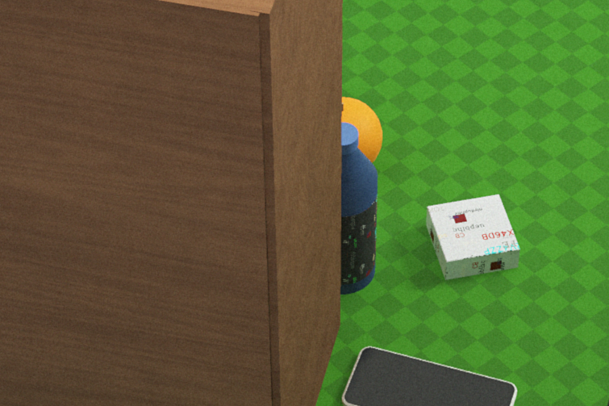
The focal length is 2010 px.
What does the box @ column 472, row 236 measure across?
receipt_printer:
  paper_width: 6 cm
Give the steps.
Distance from the camera ≈ 198.7 cm
Opposite edges: (433, 243), (512, 230)
Span in the image = √((512 - 433)² + (243 - 230)²) = 80 px
Real span = distance from the camera × span in the image / focal length = 198.7 × 80 / 2010 = 7.9 cm
